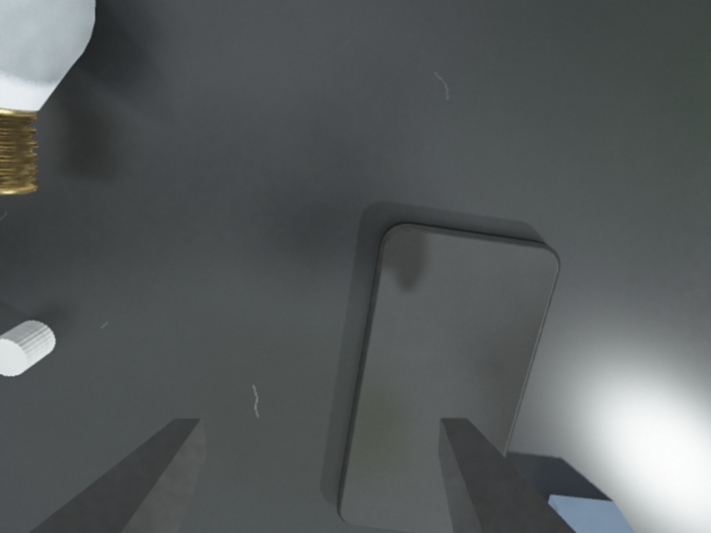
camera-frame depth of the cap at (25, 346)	180 mm
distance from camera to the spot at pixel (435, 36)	160 mm
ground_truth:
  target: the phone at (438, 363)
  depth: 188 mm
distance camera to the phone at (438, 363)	188 mm
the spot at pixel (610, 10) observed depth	157 mm
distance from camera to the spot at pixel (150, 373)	200 mm
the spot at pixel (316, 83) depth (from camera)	165 mm
